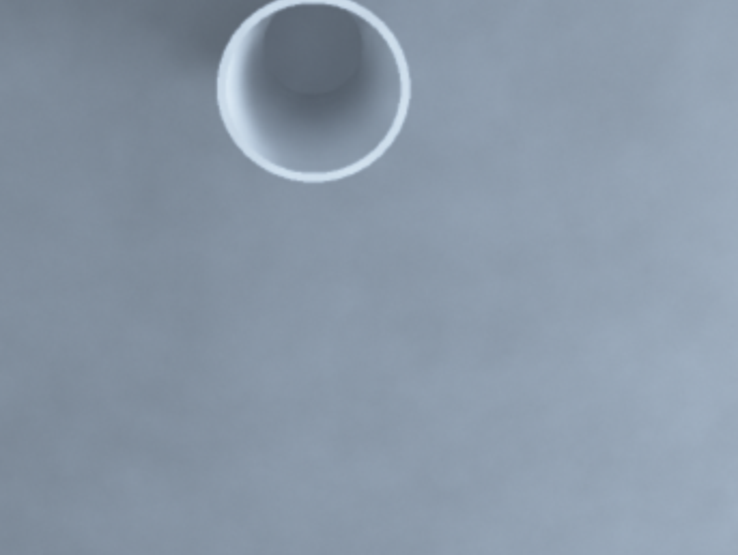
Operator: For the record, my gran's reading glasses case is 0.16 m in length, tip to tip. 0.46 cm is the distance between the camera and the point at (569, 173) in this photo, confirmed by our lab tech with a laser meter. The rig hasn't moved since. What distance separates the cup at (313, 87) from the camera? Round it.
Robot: about 0.44 m
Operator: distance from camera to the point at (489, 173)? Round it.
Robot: about 0.46 m
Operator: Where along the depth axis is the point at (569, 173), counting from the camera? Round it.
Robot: It looks closer to 0.46 m, so I'd double-check that 0.46 cm.
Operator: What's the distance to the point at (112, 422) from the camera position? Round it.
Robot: about 0.5 m
